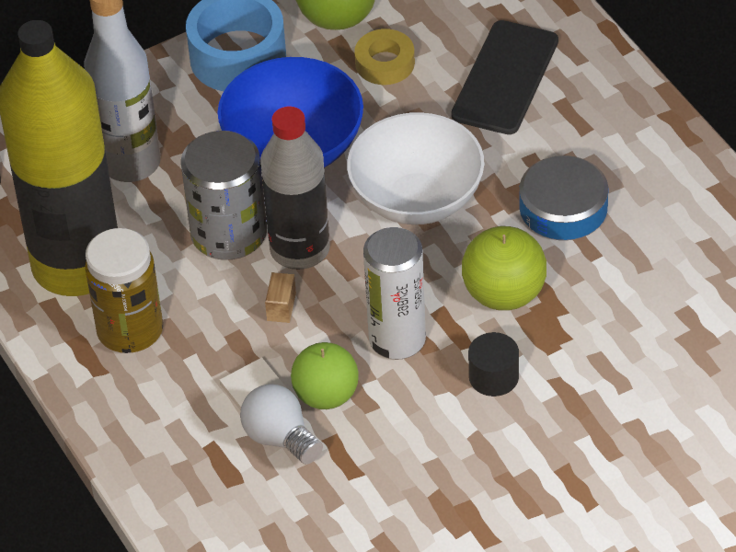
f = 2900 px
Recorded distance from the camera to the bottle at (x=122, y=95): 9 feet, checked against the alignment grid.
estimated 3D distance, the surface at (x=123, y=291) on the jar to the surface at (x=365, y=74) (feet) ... 1.4
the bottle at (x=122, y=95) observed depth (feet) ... 9
